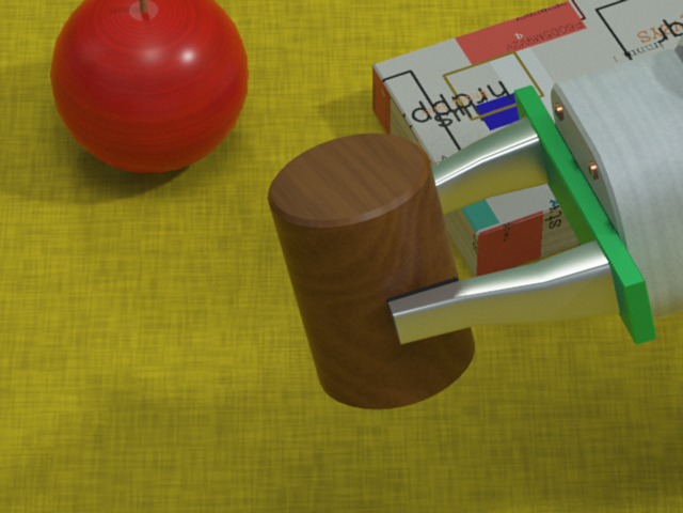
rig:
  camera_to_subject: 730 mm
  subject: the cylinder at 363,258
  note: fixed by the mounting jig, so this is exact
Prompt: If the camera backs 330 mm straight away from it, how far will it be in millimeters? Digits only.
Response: 1060

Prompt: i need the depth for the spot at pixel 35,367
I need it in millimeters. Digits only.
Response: 926

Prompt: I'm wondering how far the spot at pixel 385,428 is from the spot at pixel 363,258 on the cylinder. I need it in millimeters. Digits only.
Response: 187

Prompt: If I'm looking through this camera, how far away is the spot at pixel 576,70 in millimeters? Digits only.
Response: 975

